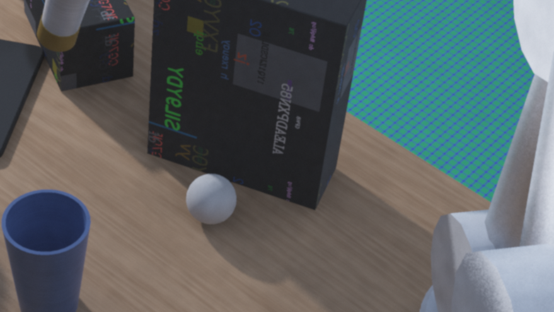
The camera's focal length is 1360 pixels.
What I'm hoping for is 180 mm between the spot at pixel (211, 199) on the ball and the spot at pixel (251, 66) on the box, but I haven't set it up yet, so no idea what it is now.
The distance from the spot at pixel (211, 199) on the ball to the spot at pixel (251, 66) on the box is 118 mm.
